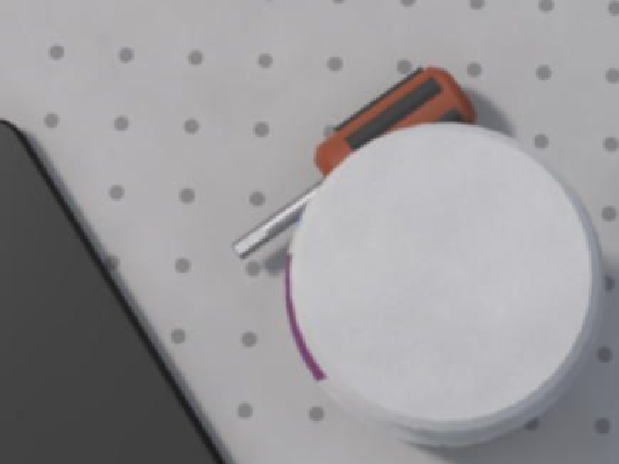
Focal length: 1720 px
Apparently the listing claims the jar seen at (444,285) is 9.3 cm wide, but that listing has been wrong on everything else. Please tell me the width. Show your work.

Distance from the camera ≈ 36.4 cm
Edges: (331, 171), (558, 398)
Size in the image = √((558 − 331)² + (398 − 171)²) = 321 px
True size = distance from the camera × size in the image / focal length = 36.4 × 321 / 1720 = 6.8 cm
